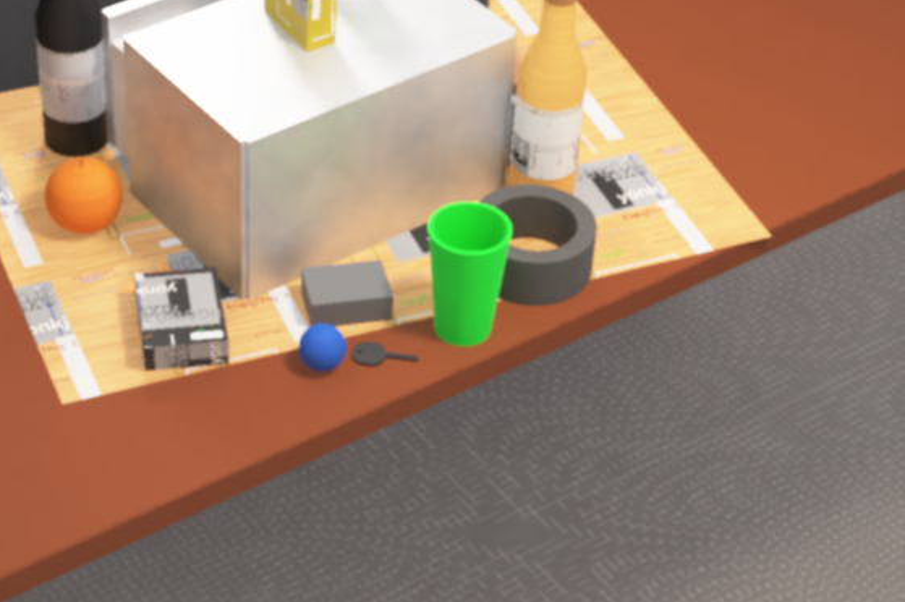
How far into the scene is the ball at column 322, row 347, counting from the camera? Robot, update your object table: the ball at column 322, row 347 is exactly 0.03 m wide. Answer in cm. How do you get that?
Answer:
Actual size = 3.0 cm, as given
Edge pixels: (305, 363), (338, 330)
Apparent size = √((338 - 305)² + (363 - 330)²) = 47 px
Focal length ≈ 2280 px
Depth = focal length · actual size / apparent size = 2280 · 3.0 / 47 = 145.5 cm
